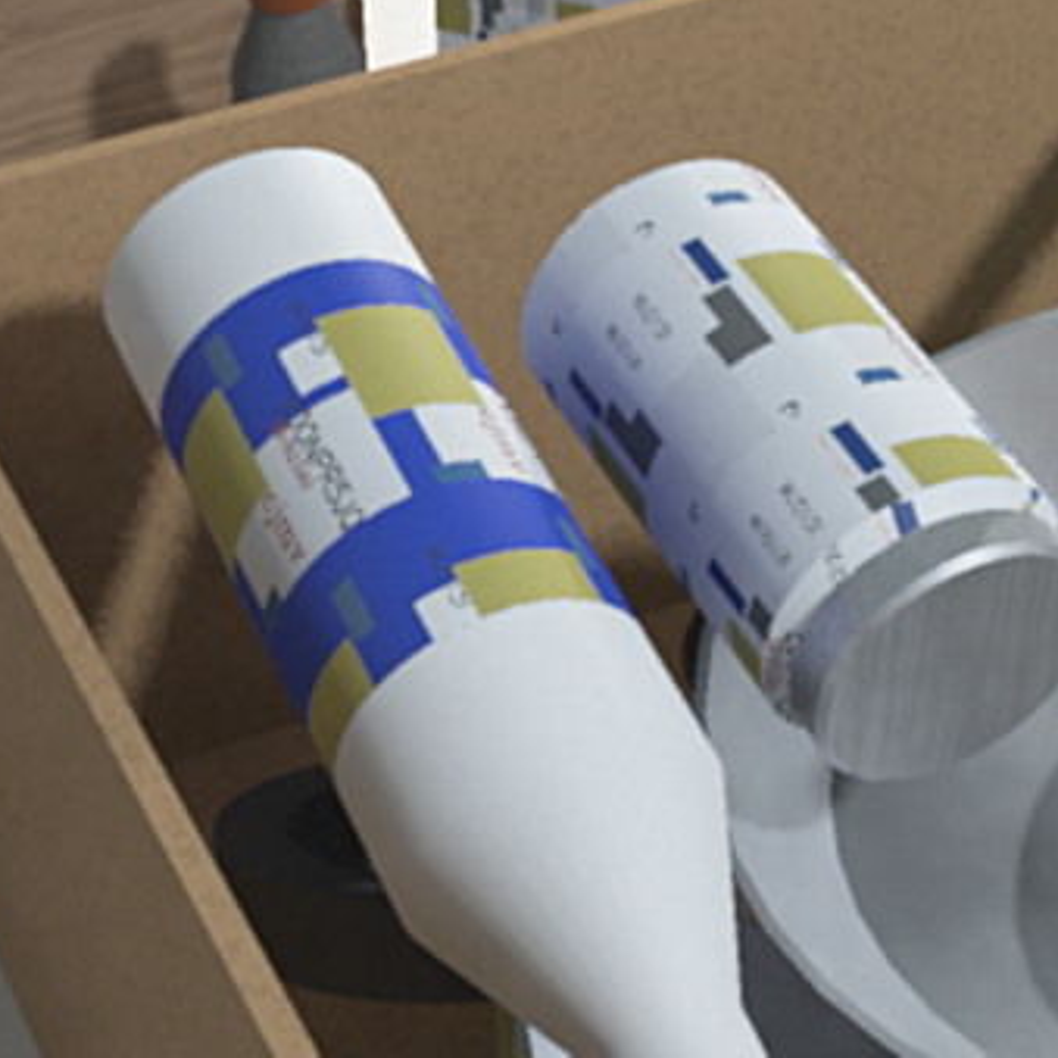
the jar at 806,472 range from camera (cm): 70.9
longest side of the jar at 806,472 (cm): 15.7
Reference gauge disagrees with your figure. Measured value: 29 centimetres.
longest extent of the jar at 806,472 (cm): 29
